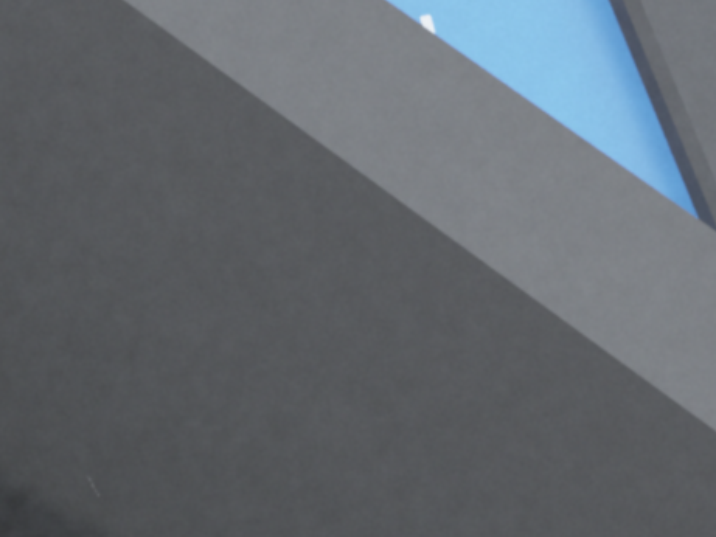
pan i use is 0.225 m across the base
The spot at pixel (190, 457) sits 0.297 m from the camera.
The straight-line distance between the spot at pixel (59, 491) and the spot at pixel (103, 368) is 0.049 m.
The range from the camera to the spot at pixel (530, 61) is 0.477 m.
